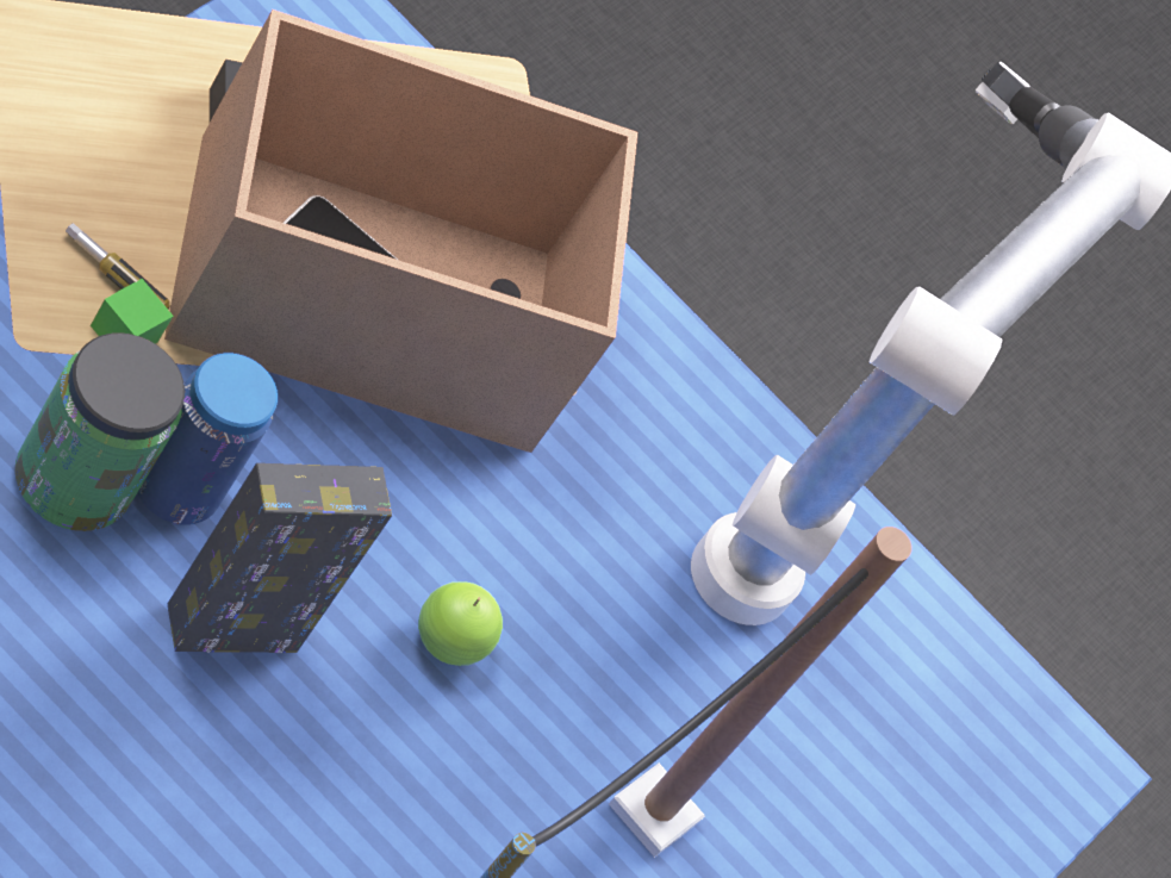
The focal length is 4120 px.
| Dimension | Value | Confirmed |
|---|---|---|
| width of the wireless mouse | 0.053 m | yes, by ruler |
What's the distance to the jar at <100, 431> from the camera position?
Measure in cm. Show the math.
Real span: about 8.8 cm
Opposite edges: (46, 399), (154, 463)
Span in the image = sqrt((154 - 46)^2 + (463 - 399)^2) = 126 px
Distance = focal length * real span / span in the image = 4120 * 8.8 / 126 = 287.7 cm
